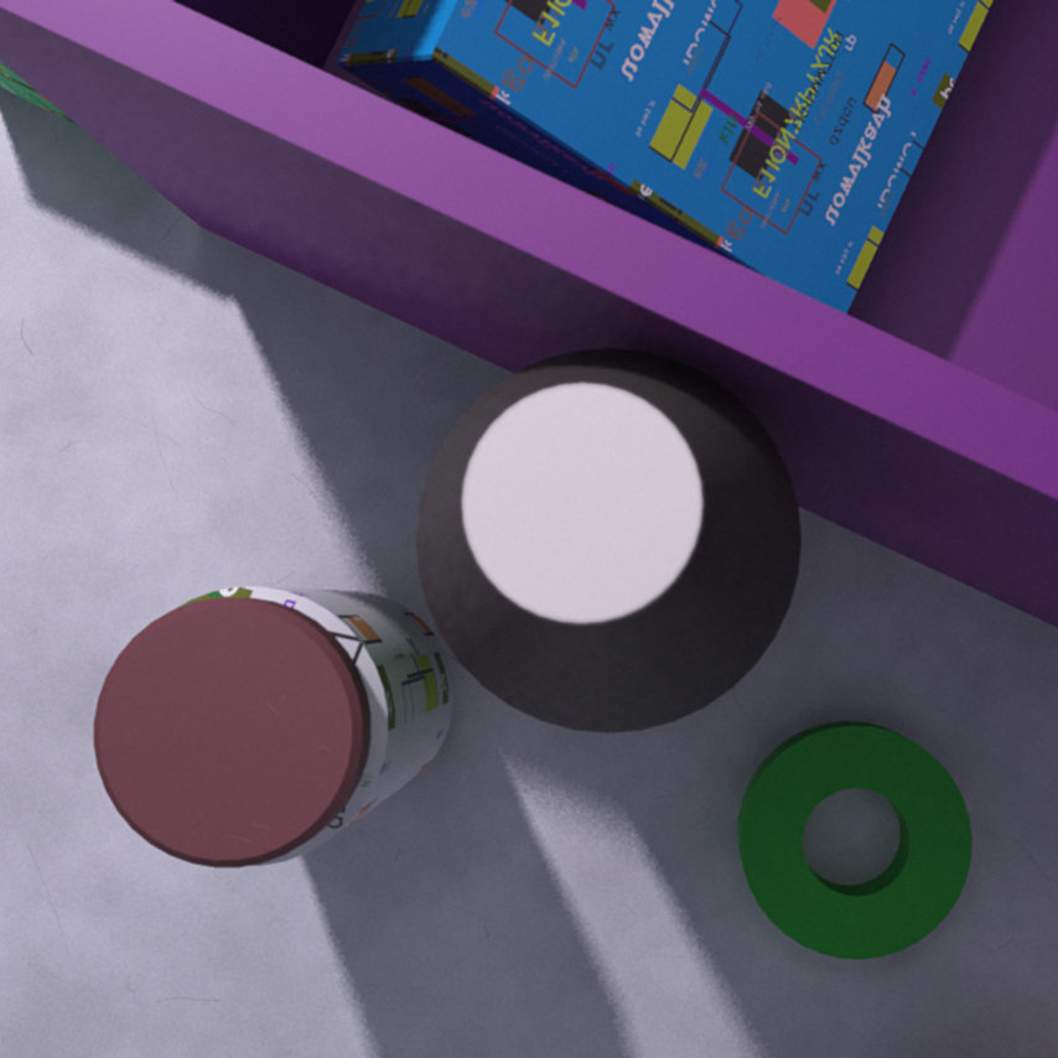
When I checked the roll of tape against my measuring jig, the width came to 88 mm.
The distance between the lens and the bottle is 258 mm.
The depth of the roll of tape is 615 mm.
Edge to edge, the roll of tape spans 88 mm.
